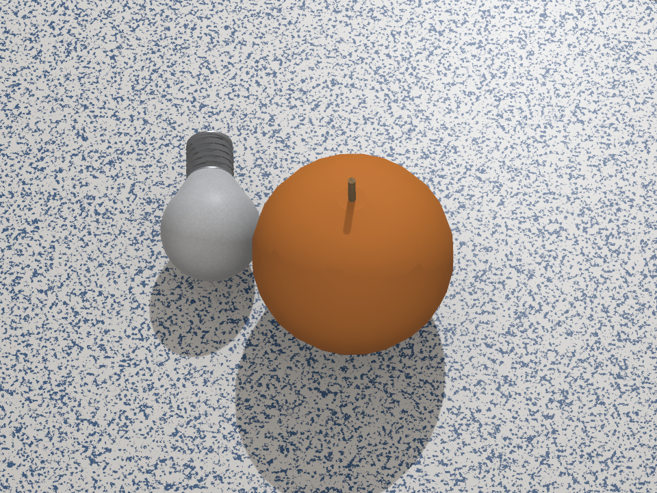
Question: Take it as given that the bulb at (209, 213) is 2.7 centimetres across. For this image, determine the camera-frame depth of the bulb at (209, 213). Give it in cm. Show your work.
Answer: Physical size = 2.7 cm (as stated)
Opposite edges: (171, 199), (259, 214)
Size in the image = √((259 - 171)² + (214 - 199)²) = 89 px
Focal length ≈ 2920 px
Depth = focal length · physical size / size in the image = 2920 · 2.7 / 89 = 88.6 cm
